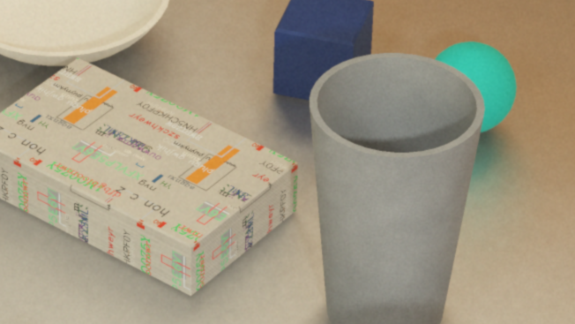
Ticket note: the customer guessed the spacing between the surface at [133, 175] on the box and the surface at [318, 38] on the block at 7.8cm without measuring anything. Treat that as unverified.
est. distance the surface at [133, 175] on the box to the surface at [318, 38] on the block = 11.8cm.
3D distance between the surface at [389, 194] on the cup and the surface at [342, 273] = 5.3cm.
